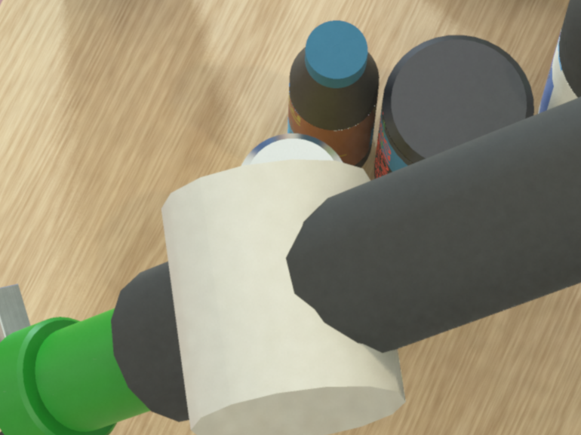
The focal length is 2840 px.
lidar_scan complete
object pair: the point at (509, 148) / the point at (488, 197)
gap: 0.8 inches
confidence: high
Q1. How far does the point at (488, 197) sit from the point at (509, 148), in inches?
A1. 0.8 inches

